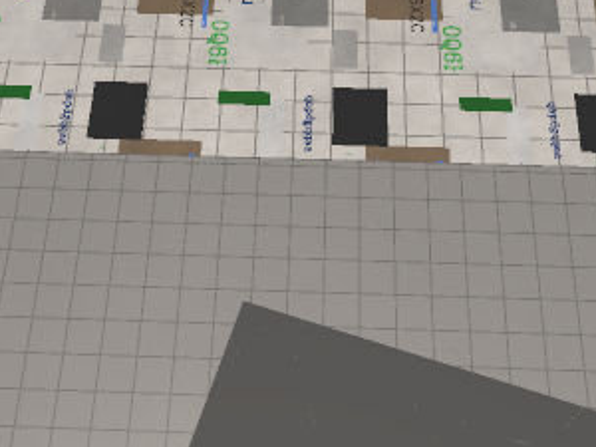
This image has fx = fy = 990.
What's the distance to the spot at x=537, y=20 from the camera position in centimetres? 141 cm
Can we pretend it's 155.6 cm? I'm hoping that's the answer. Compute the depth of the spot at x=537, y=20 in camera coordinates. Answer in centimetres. 141 cm
